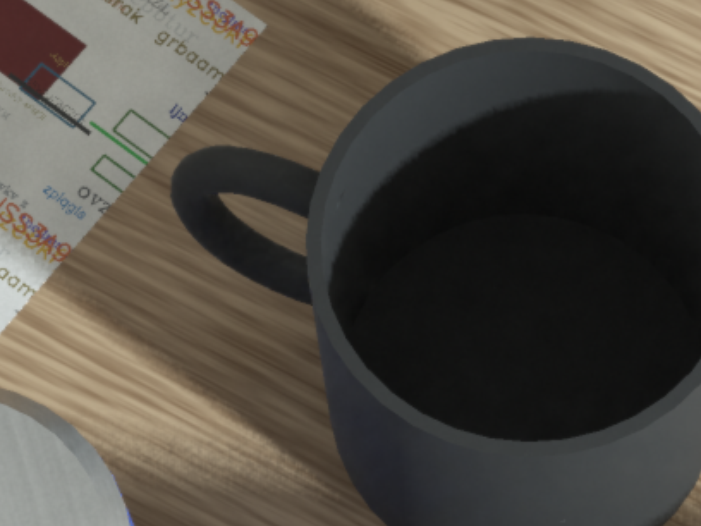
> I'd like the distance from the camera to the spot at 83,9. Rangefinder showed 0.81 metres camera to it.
No need to estimate: it's 0.81 metres.
